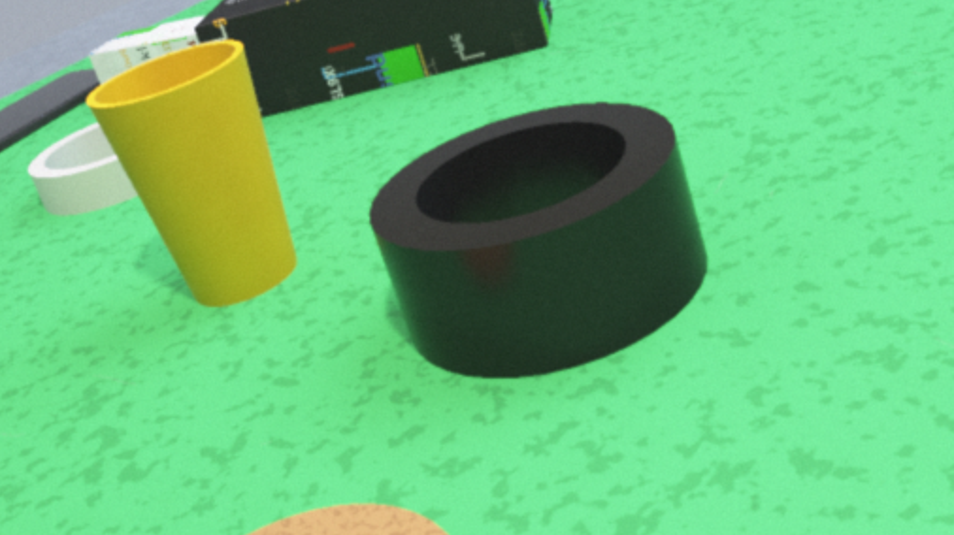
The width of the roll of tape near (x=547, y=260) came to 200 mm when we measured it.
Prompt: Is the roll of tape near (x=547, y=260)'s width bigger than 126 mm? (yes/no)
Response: Yes.

